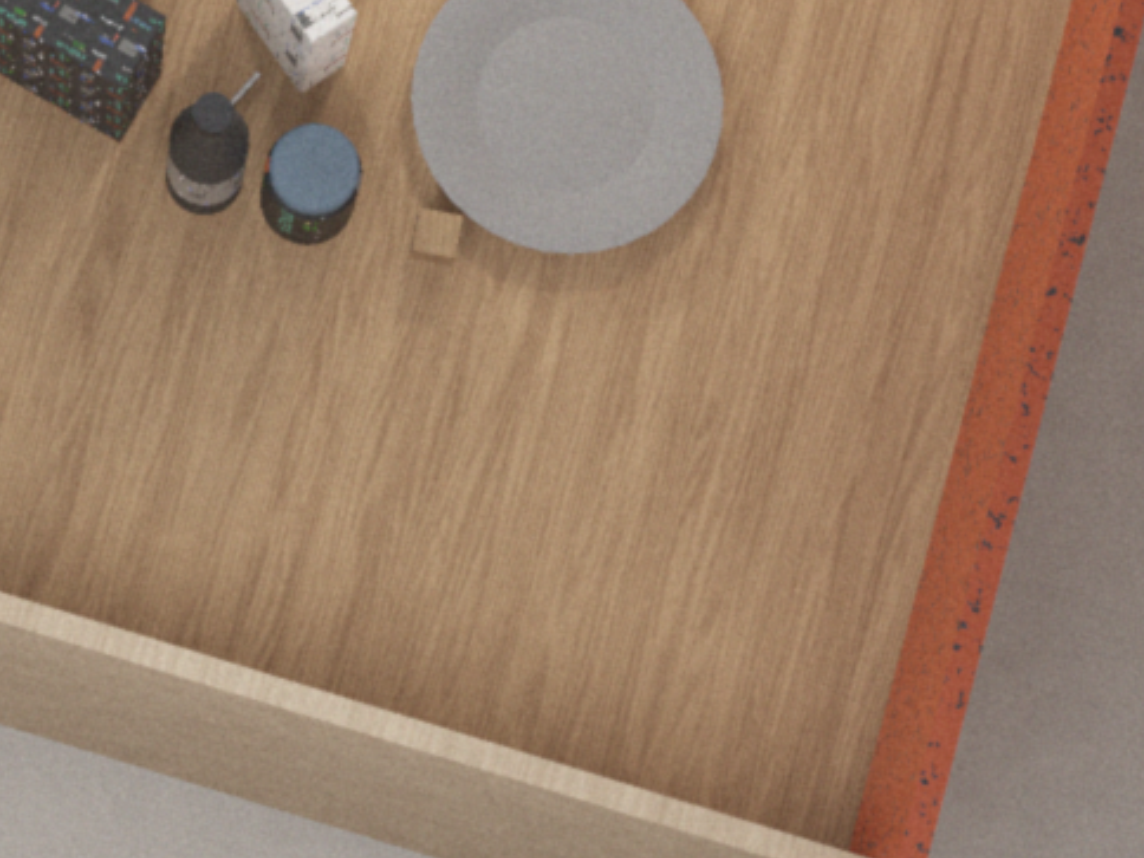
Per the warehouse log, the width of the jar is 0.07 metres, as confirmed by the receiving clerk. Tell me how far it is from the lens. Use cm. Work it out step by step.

Actual size ~ 7.0 cm, as given
Edge pixels: (265, 171), (356, 197)
Size in the image = sqrt((356 - 265)**2 + (197 - 171)**2) = 95 px
Focal length ~ 4820 px
Depth = focal length * actual size / size in the image = 4820 * 7.0 / 95 = 355.2 cm
